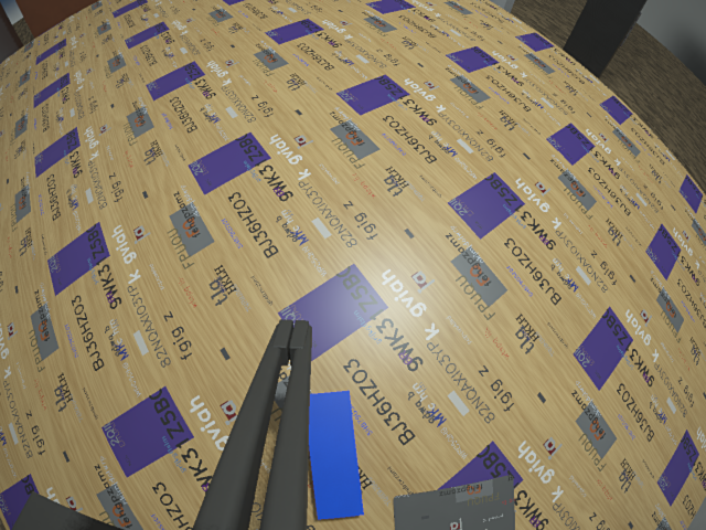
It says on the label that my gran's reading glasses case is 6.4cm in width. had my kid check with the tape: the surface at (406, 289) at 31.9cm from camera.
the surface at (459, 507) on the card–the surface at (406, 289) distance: 19.9cm
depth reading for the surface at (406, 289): 31.9cm
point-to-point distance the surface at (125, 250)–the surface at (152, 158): 12cm
